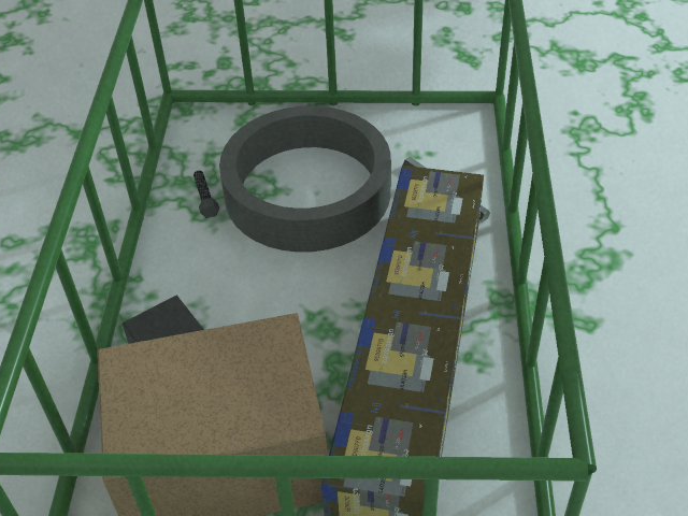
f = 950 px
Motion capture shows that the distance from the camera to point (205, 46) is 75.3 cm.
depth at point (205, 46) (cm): 75.3
